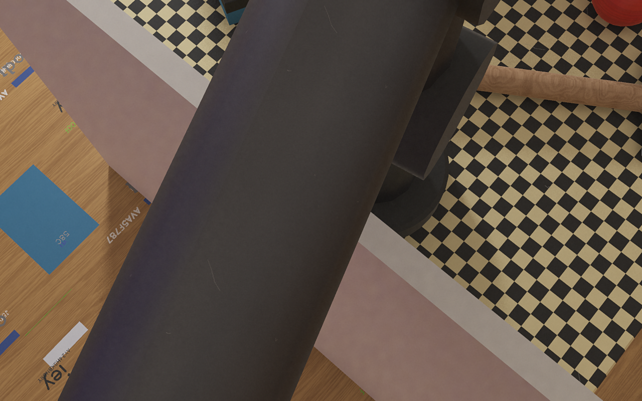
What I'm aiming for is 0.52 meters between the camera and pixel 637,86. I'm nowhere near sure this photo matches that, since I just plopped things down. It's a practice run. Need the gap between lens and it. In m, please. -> 0.676
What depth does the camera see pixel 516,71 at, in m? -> 0.682
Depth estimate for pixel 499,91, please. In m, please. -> 0.689
